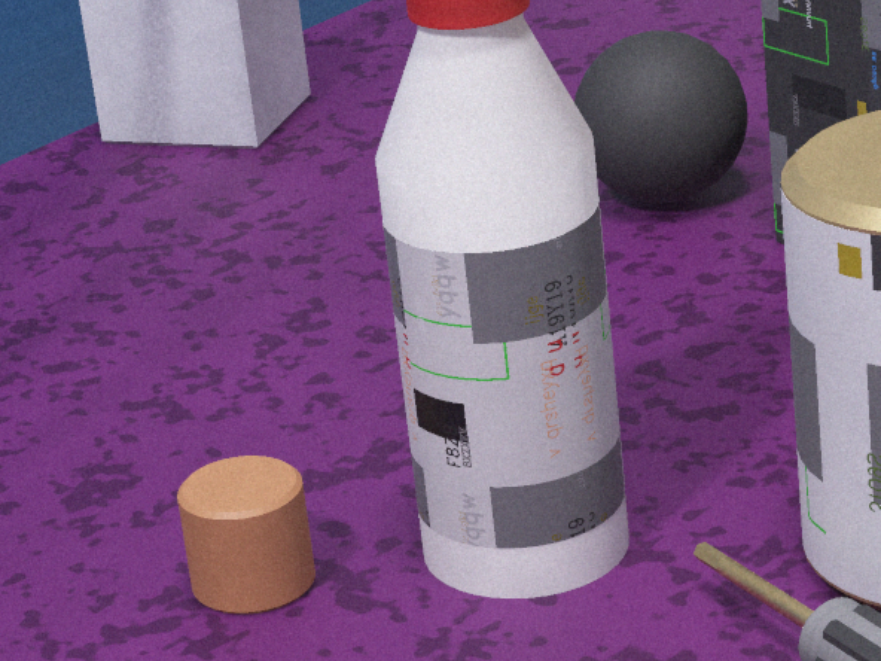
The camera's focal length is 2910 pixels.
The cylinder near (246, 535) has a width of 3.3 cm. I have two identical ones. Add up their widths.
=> 6.6 cm
